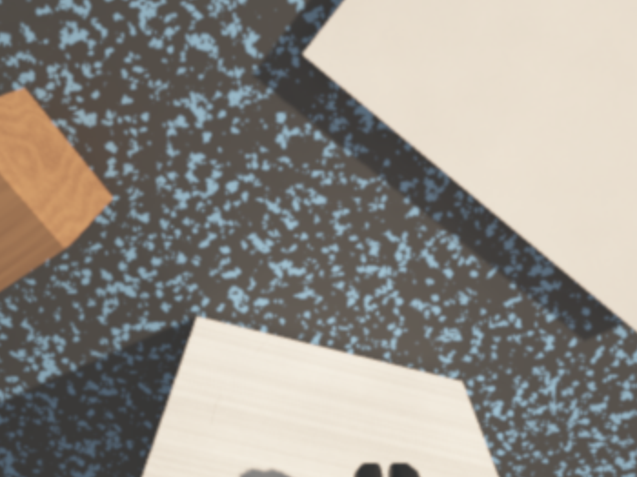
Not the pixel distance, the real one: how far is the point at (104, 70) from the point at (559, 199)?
Around 0.083 meters
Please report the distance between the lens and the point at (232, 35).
Around 0.106 meters
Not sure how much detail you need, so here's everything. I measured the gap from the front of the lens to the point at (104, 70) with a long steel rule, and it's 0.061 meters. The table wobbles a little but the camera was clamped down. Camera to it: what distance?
0.061 meters
